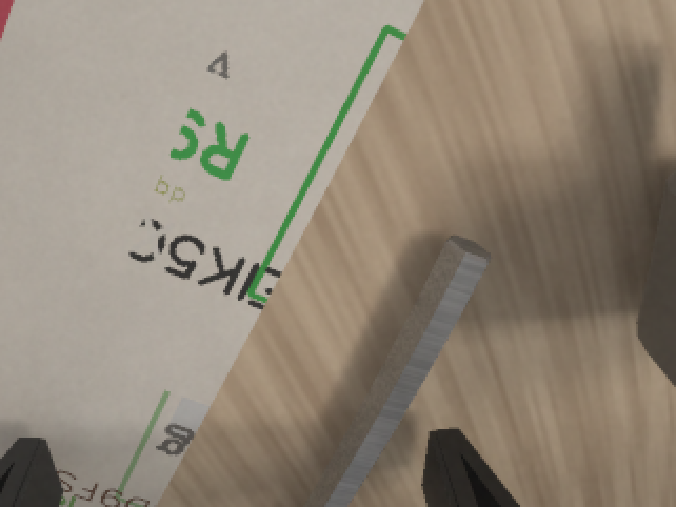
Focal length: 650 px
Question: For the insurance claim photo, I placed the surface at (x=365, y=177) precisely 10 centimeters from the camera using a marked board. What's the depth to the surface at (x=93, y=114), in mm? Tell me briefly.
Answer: That's 90 mm.

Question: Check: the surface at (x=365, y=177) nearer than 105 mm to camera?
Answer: Yes.

